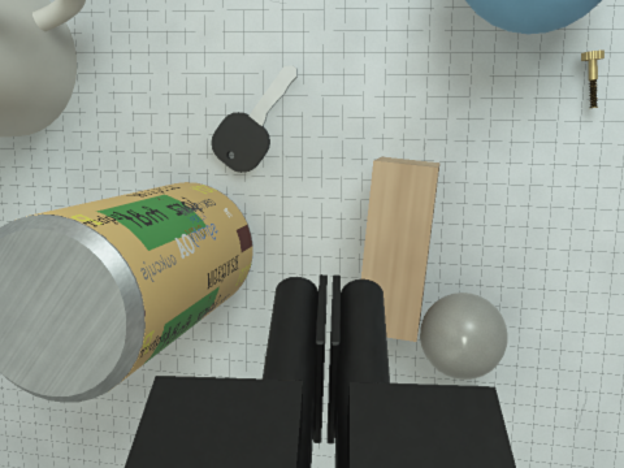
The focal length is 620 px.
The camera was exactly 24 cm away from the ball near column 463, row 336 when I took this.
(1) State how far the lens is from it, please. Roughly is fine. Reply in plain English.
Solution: 24 cm.
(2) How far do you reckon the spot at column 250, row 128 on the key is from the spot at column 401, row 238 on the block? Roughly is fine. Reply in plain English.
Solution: It comes to 9 cm.
